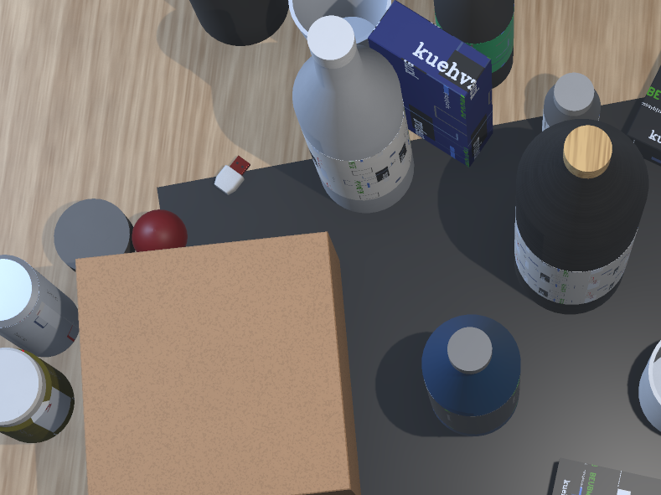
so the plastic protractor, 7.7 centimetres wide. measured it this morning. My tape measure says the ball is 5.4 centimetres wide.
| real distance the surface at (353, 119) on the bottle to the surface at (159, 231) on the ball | 31.9 centimetres |
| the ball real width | 5.4 centimetres |
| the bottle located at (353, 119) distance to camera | 160.3 centimetres |
